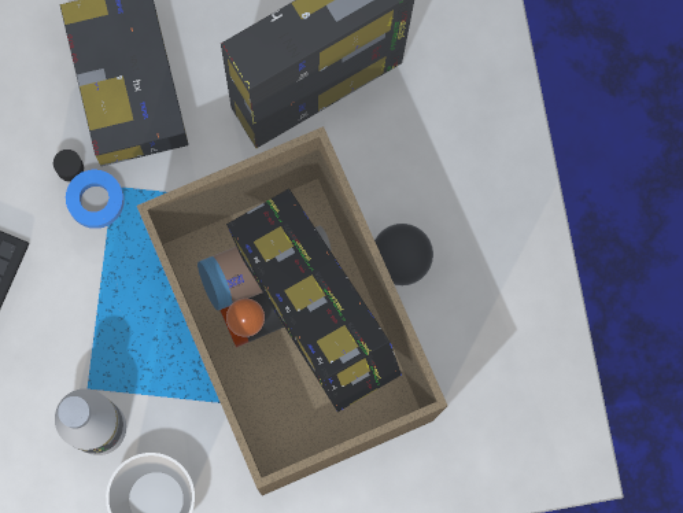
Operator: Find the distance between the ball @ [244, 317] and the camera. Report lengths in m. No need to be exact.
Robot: about 2 m
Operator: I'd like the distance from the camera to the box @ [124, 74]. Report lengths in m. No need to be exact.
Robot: about 2.1 m
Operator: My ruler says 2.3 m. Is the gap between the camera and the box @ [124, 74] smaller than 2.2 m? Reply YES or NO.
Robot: NO
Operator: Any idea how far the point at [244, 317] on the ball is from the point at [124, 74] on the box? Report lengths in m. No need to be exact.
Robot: about 0.3 m
